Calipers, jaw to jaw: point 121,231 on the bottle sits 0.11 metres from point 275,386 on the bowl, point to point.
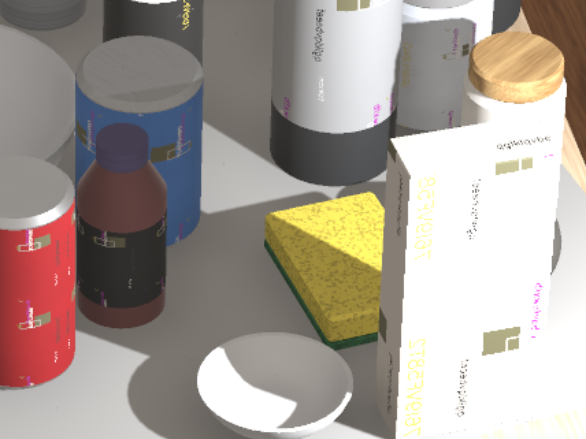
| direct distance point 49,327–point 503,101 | 0.27 metres |
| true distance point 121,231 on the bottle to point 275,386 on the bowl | 0.11 metres |
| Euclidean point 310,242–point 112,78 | 0.13 metres |
